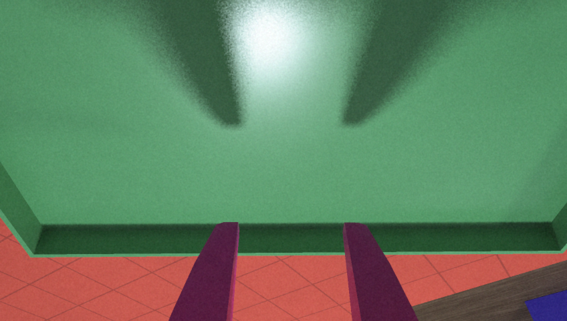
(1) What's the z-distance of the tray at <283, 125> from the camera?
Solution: 140 millimeters.
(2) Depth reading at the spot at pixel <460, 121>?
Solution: 140 millimeters.
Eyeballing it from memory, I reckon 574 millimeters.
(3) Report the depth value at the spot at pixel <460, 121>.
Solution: 140 millimeters.
